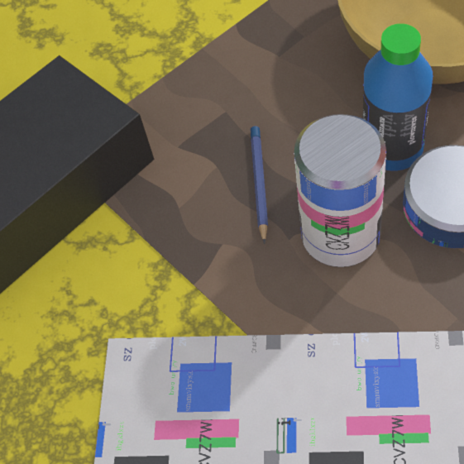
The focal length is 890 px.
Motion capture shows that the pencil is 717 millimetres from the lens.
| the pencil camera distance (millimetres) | 717 |
